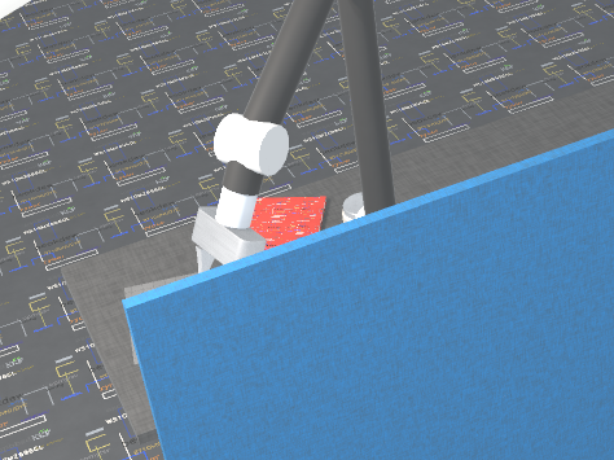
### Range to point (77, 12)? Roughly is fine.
5.2 metres

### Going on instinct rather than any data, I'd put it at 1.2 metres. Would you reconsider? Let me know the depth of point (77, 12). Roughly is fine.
5.2 metres

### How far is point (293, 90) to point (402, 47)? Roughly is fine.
2.8 metres

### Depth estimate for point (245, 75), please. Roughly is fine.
4.6 metres

